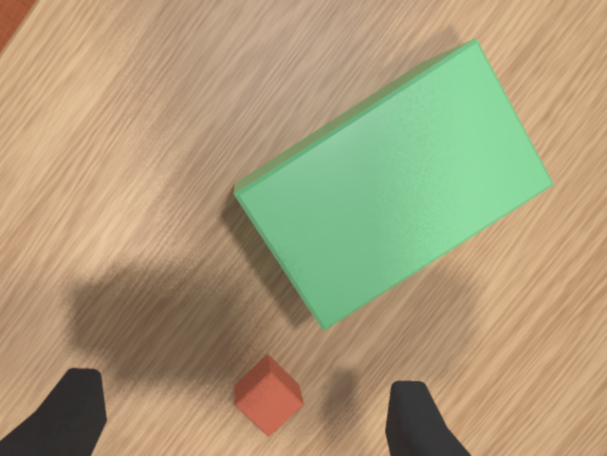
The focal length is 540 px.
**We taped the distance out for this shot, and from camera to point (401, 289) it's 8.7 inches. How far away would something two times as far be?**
17.4 inches

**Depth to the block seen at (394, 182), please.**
6.4 inches

